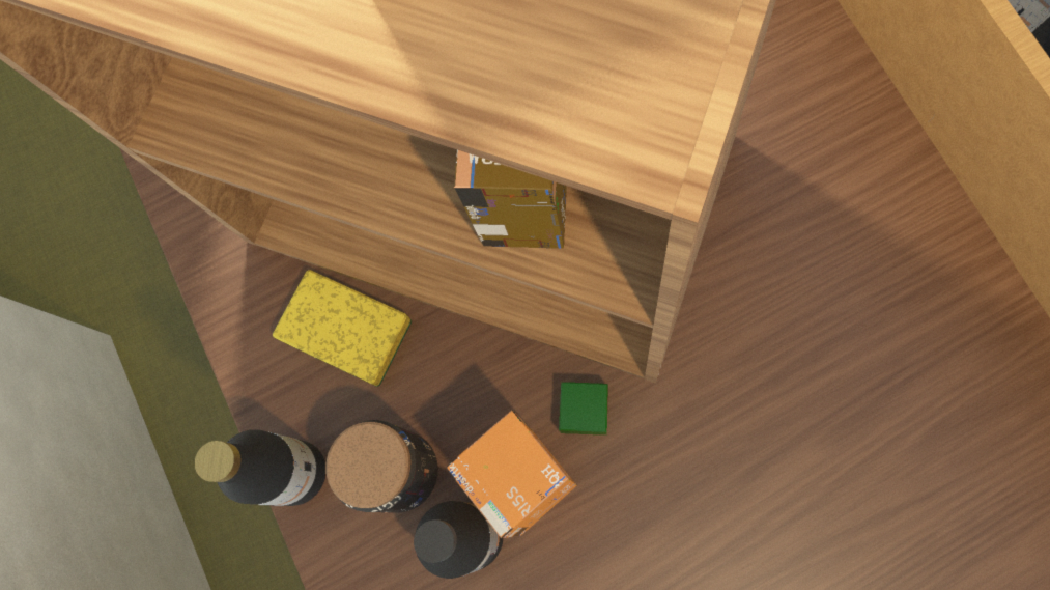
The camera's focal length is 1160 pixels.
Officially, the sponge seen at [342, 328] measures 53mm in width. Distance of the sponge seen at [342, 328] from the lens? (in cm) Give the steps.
True size = 5.3 cm (as stated)
Edge pixels: (326, 362), (358, 293)
Apparent size = √((358 − 326)² + (362 − 293)²) = 76 px
Distance = focal length × true size / apparent size = 1160 × 5.3 / 76 = 80.9 cm
